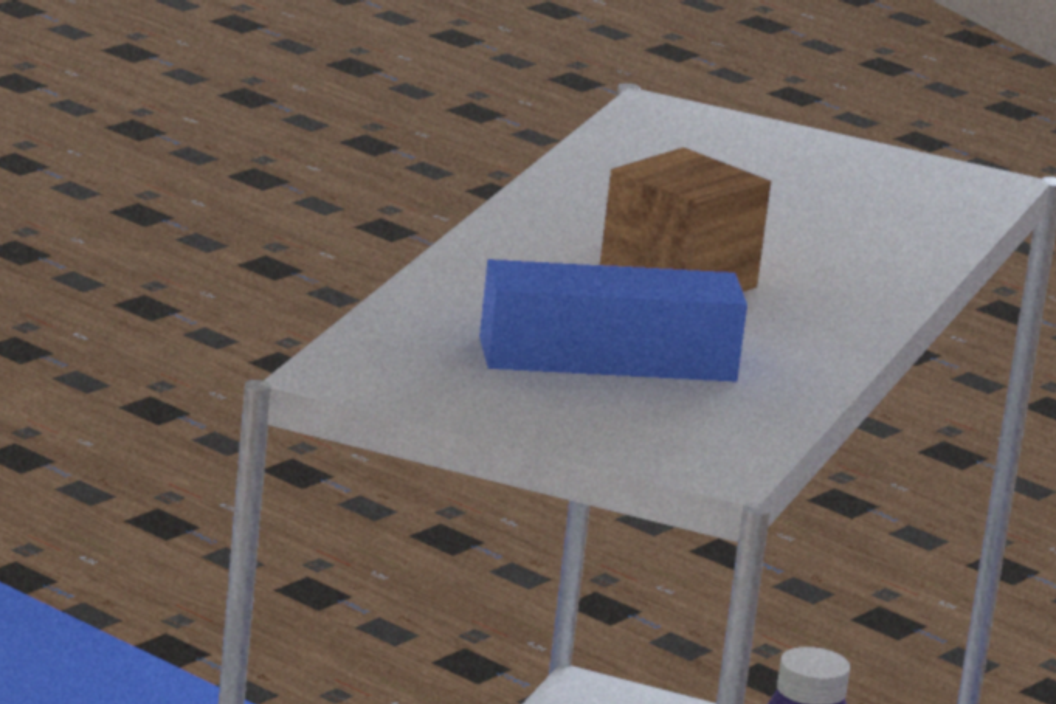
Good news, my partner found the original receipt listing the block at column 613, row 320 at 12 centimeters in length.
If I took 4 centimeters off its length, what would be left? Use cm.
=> 8 centimeters.
